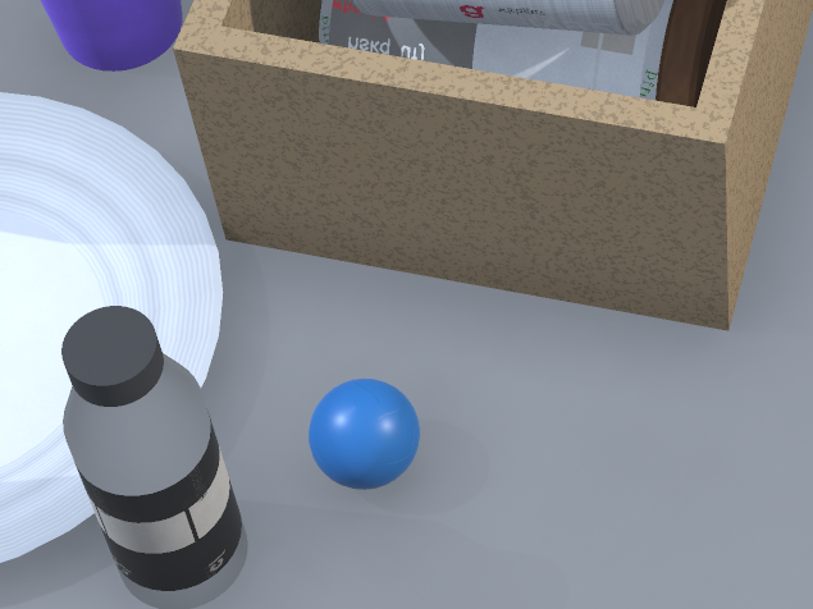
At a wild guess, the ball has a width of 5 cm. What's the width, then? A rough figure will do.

Just about 4 cm.

